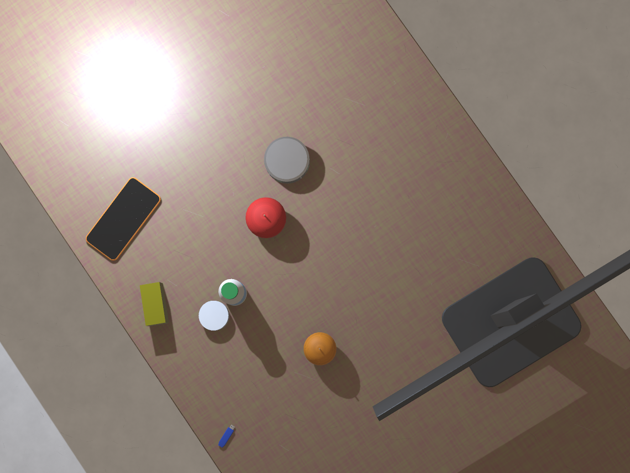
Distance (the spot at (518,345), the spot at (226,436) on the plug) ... 1.9 feet.
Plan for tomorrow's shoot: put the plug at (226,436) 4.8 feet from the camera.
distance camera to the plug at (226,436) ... 7.7 feet.
